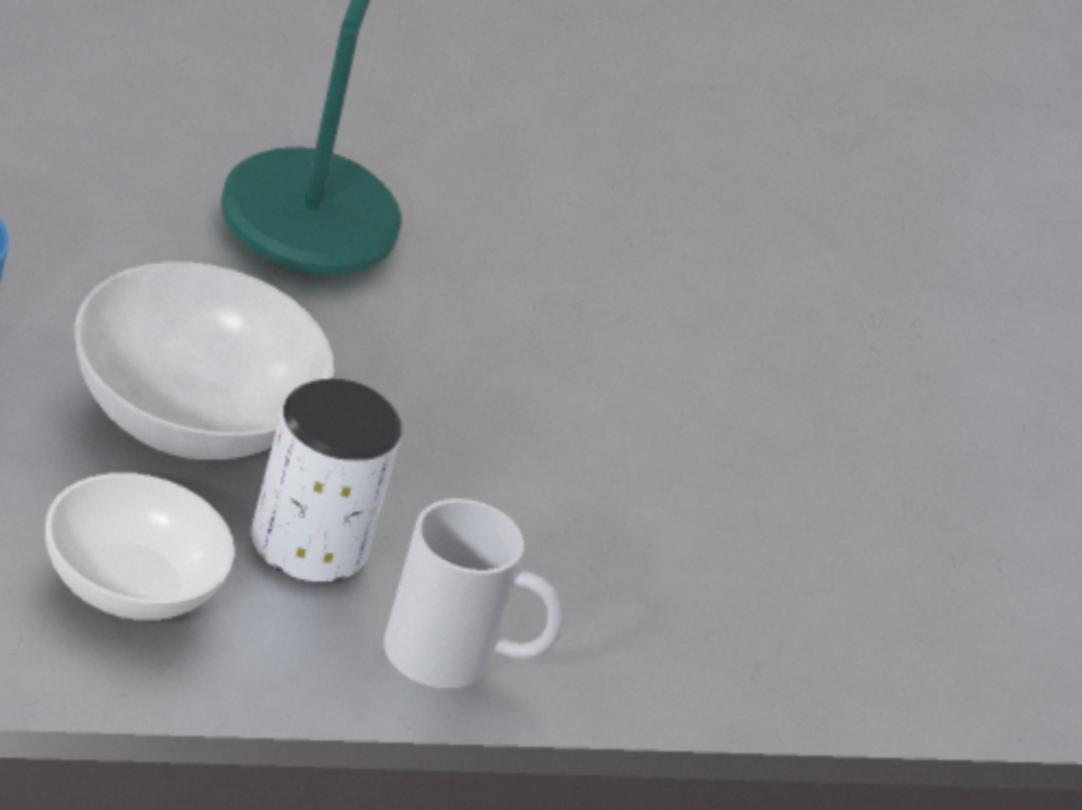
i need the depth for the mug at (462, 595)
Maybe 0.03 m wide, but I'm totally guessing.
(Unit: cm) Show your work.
Real size ~ 10.2 cm
Edges: (400, 579), (562, 624)
Size in pixels = sqrt((562 - 400)**2 + (624 - 579)**2) = 168 px
Focal length ~ 6620 px
Depth = focal length * real size / size in pixels = 6620 * 10.2 / 168 = 401.9 cm
